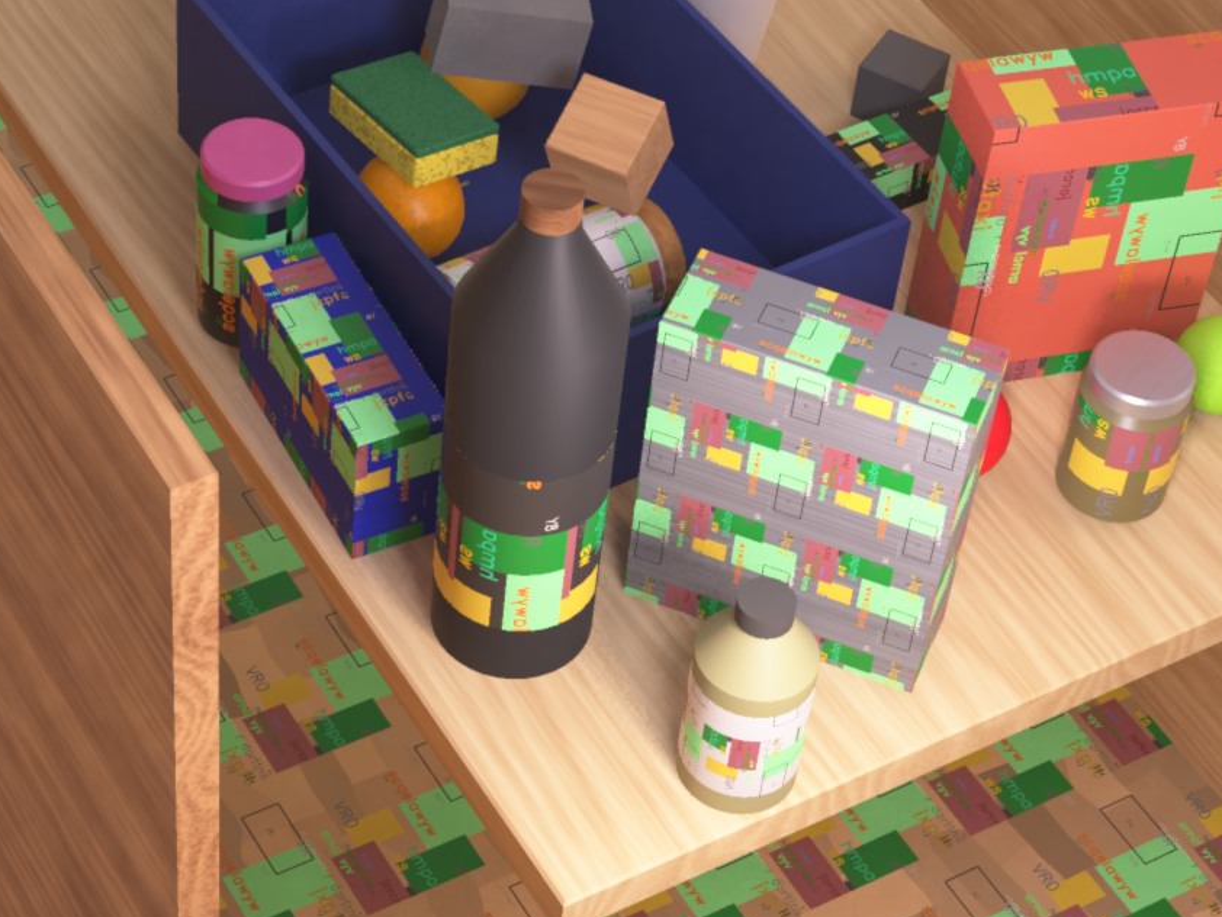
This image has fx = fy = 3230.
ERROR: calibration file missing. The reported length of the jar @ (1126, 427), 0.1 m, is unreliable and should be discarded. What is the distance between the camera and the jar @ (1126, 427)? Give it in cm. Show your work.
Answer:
Real span: about 11.0 cm
Edges: (1097, 518), (1154, 334)
Span in the image = sqrt((1154 - 1097)^2 + (518 - 334)^2) = 193 px
Distance = focal length * real span / span in the image = 3230 * 11.0 / 193 = 184.1 cm
